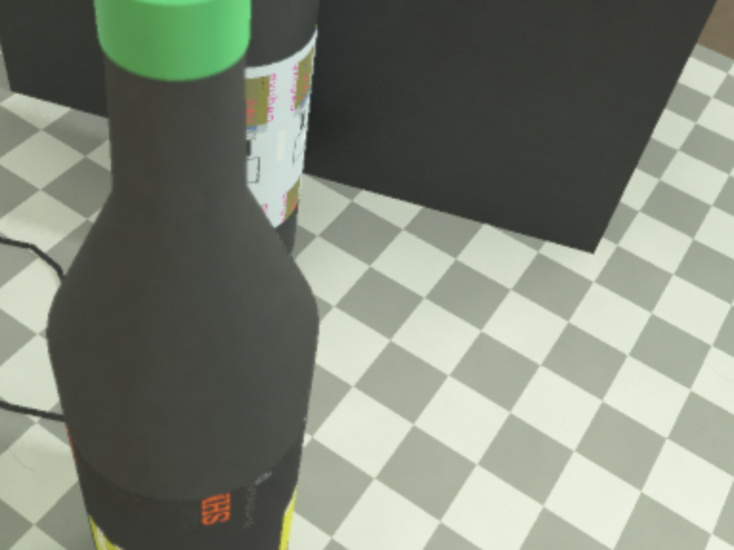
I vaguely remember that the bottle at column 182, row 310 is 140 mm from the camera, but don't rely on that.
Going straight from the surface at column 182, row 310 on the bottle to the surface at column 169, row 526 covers 90 mm.
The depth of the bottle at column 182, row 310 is 218 mm.
